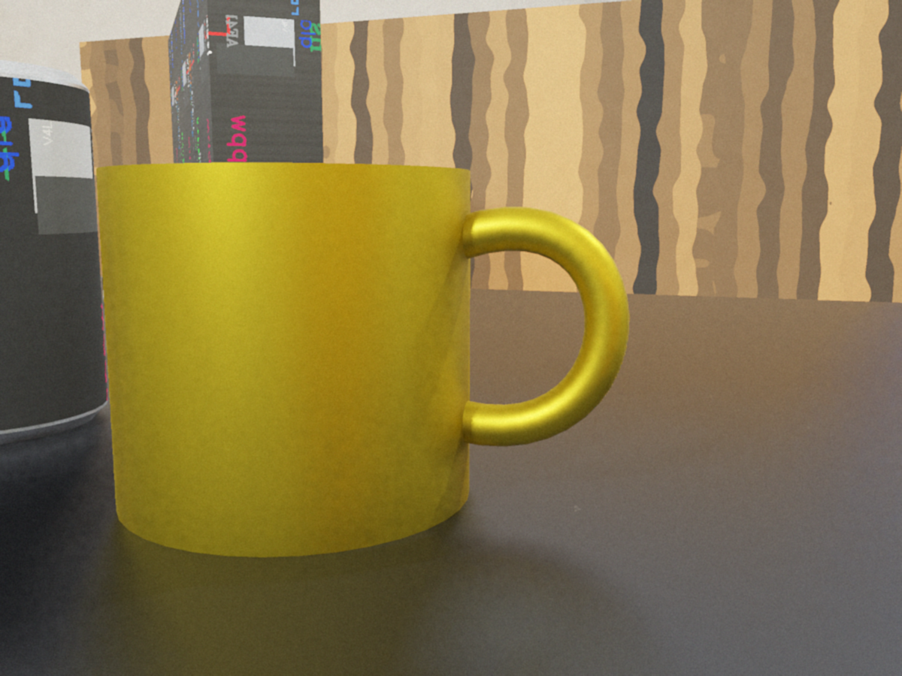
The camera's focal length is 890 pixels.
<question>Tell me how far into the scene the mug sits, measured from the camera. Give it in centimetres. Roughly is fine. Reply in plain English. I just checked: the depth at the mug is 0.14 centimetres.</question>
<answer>I think there's been a mix-up: it looks like 17 centimetres, not 0.14 centimetres.</answer>
